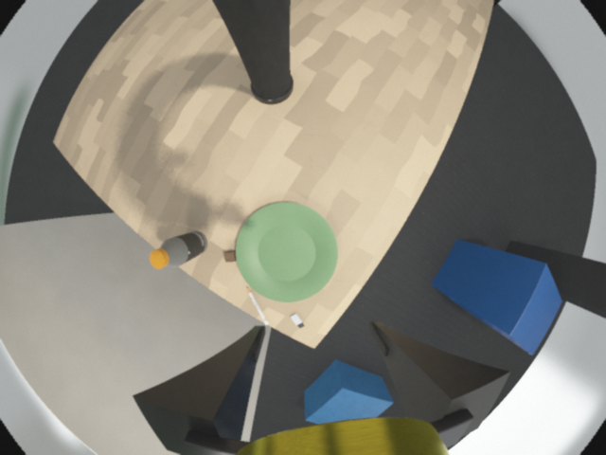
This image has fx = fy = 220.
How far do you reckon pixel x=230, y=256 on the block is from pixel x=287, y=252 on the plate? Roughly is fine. Roughly 4 inches
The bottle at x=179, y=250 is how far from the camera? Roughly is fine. Roughly 13 inches
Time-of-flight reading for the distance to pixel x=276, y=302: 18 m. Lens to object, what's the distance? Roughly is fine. That 18 m doesn't fit this picture. I'd estimate 18 inches.
